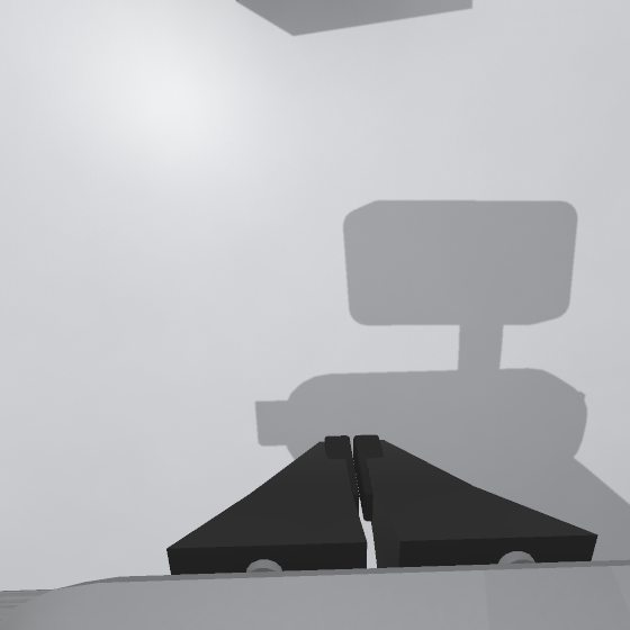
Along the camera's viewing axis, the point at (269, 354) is 15 cm out.
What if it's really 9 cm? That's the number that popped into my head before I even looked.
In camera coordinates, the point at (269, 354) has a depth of 15 cm.
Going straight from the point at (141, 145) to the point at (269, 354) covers 8 cm.
